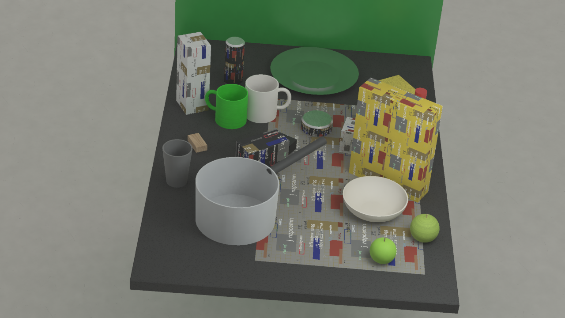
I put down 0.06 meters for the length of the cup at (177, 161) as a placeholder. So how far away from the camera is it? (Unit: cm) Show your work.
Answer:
Real span ~ 12.0 cm
Edges: (177, 139), (177, 187)
Span in pixels = 187 - 139 = 48 px
Focal length ~ 1260 px
Depth = focal length * real span / span in pixels = 1260 * 12.0 / 48 = 315.0 cm
